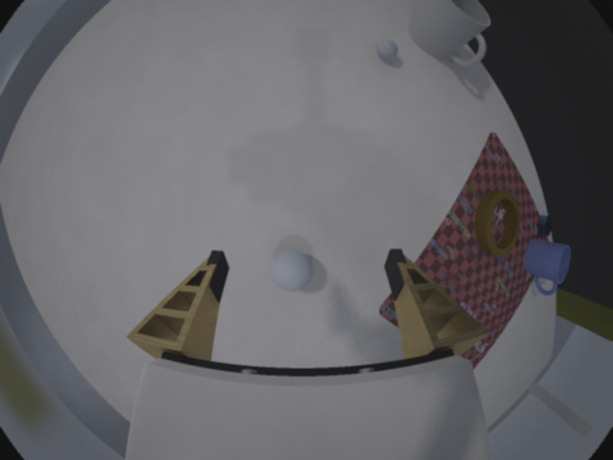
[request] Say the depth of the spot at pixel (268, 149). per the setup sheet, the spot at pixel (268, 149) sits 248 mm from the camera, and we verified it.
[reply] The depth is 248 mm.
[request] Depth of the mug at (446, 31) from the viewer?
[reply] 181 mm from the camera.
